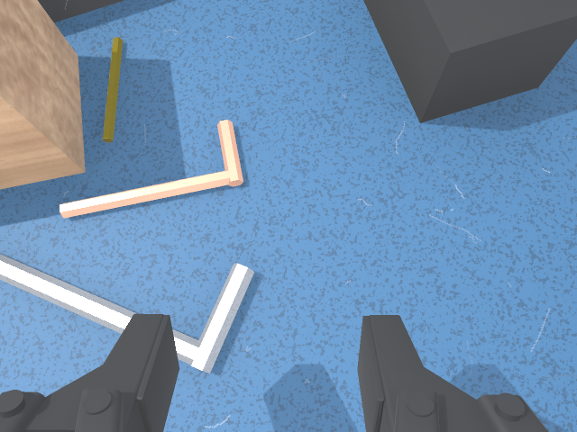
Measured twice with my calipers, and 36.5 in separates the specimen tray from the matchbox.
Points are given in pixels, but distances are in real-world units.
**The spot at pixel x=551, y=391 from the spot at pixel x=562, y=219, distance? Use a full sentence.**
A straight line from the spot at pixel x=551, y=391 to the spot at pixel x=562, y=219 would be 2.2 in long.

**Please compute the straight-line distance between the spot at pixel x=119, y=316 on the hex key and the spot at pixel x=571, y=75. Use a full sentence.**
In the real scene, the spot at pixel x=119, y=316 on the hex key and the spot at pixel x=571, y=75 are separated by 7 in, point to point.

